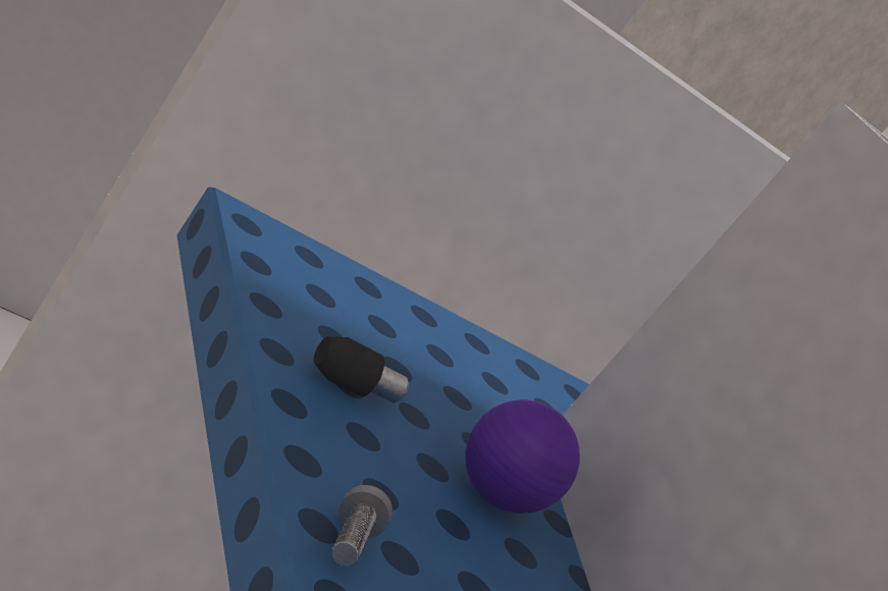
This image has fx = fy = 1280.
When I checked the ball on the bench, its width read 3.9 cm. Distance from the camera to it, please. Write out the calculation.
True size ~ 3.9 cm (as stated)
Opposite edges: (482, 496), (563, 415)
Size in the image = sqrt((563 - 482)**2 + (496 - 415)**2) = 115 px
Distance = focal length * true size / size in the image = 1280 * 3.9 / 115 = 43.4 cm
